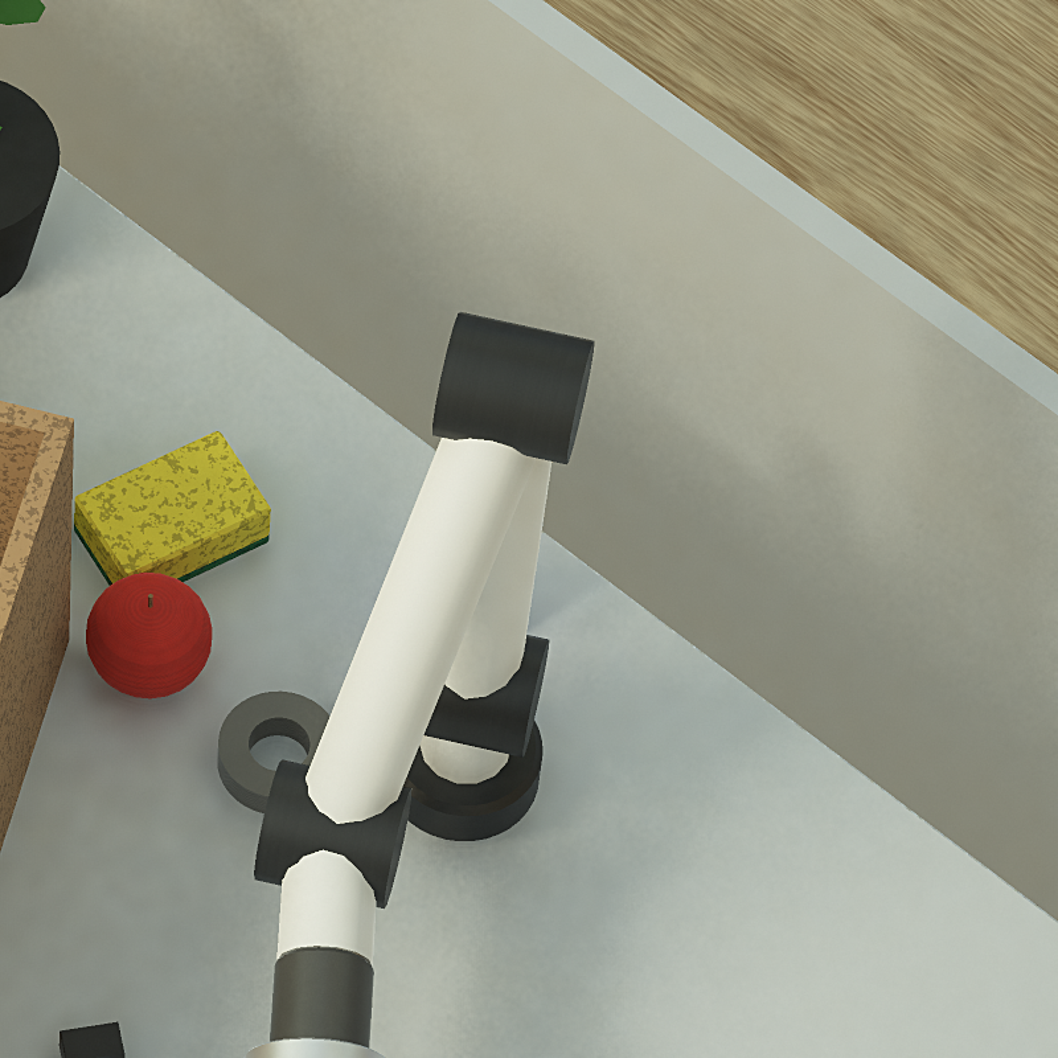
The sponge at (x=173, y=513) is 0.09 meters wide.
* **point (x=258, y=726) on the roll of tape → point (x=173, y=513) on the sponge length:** 0.18 meters
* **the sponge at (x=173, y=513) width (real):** 0.09 meters
